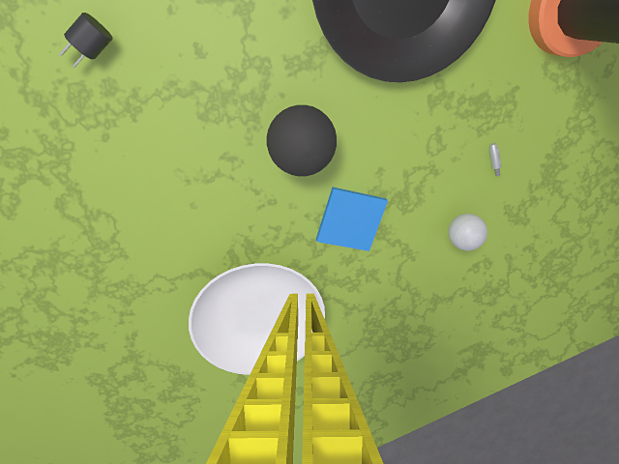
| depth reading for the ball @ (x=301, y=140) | 16 inches |
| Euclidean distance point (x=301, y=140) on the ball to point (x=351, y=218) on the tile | 5.4 inches |
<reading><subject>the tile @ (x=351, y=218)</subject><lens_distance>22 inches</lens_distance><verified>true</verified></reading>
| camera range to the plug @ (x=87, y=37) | 16.1 inches |
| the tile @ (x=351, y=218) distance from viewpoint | 22 inches |
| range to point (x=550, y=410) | 91.7 inches |
